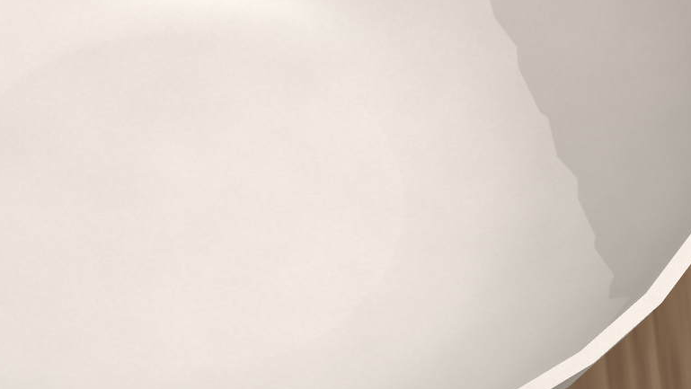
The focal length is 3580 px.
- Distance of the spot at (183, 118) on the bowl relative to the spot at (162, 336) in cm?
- 5.1 centimetres
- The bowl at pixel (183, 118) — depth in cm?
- 64.4 centimetres
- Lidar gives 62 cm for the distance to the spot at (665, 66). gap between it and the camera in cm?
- 62 centimetres
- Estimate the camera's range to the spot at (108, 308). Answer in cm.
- 61.3 centimetres
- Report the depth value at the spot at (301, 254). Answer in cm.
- 62.3 centimetres
